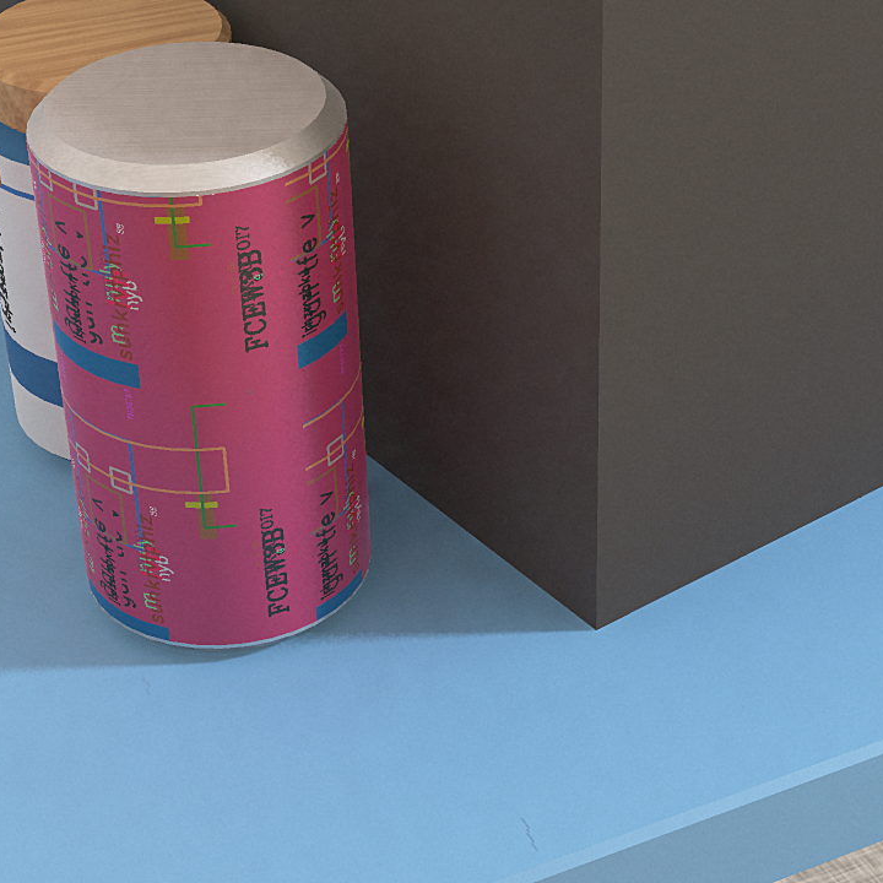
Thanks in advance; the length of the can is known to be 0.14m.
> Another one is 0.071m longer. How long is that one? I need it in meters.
0.211m.
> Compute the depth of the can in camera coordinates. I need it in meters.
0.509m.
